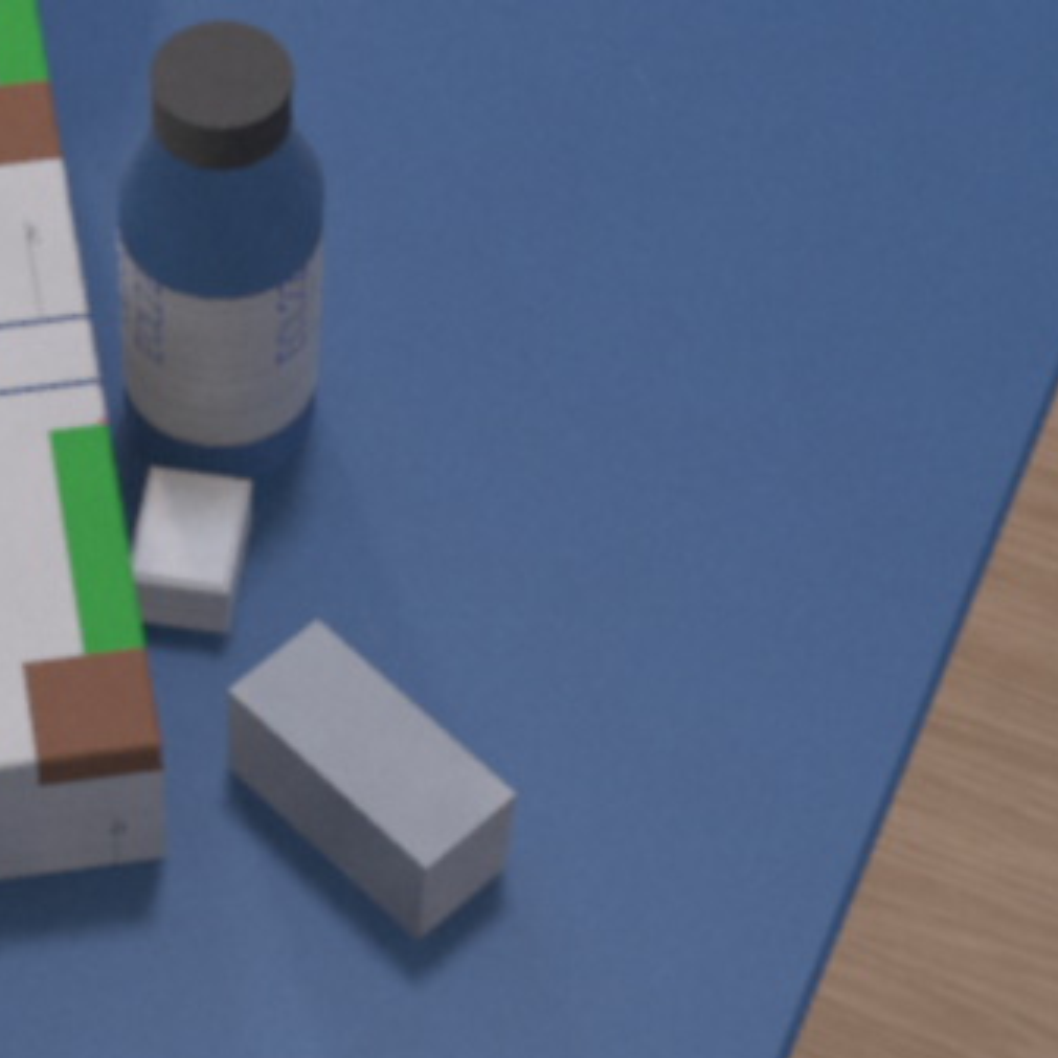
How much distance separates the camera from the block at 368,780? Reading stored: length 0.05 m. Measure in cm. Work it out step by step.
Physical size = 5.0 cm (from the question)
Edges: (254, 672), (485, 884)
Size in pixels = √((485 − 254)² + (884 − 672)²) = 314 px
Focal length ≈ 3220 px
Distance = focal length × physical size / size in pixels = 3220 × 5.0 / 314 = 51.3 cm
